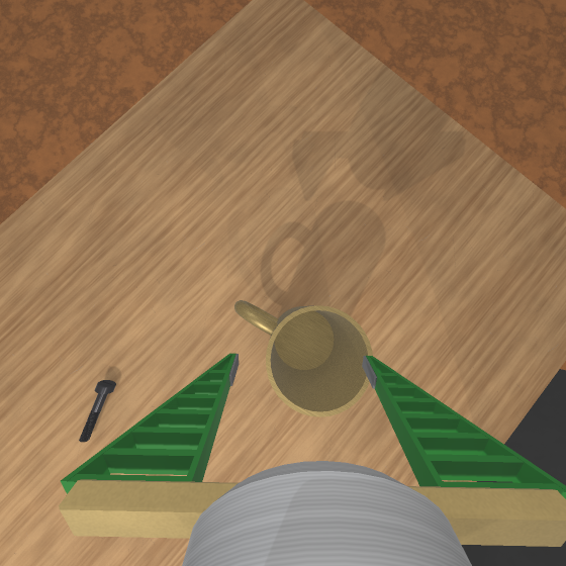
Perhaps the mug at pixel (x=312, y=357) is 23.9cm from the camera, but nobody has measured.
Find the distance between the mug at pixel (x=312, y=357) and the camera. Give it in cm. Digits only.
22
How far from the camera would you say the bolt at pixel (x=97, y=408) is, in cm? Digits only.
20.6
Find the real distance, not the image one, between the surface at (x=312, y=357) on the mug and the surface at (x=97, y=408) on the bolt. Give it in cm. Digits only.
21
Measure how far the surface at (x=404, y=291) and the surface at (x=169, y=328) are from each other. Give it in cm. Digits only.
25
